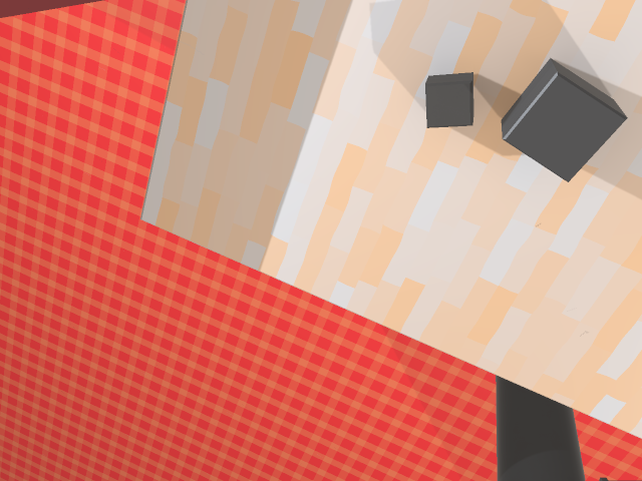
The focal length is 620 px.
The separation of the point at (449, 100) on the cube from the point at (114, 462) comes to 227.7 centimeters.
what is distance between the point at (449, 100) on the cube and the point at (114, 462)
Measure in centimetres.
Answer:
227.7 centimeters
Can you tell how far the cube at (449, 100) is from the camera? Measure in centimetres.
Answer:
36.9 centimeters
